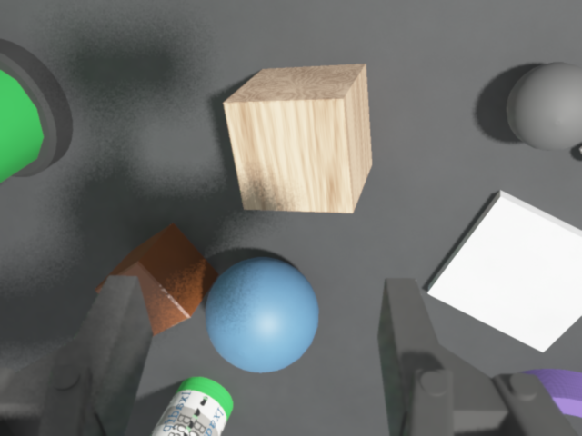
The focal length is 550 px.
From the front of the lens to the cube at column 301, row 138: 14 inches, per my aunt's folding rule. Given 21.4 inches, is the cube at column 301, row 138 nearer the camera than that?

yep

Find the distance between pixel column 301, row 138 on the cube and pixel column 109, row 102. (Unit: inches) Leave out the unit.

8.4

